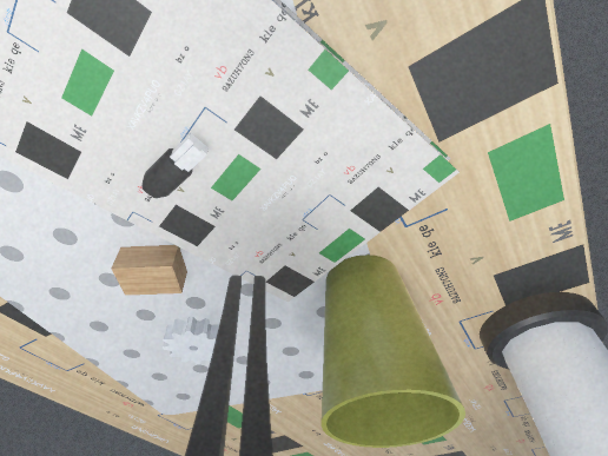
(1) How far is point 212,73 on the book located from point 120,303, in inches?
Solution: 8
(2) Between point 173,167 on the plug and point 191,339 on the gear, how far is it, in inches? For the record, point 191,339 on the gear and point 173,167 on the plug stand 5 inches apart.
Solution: 5
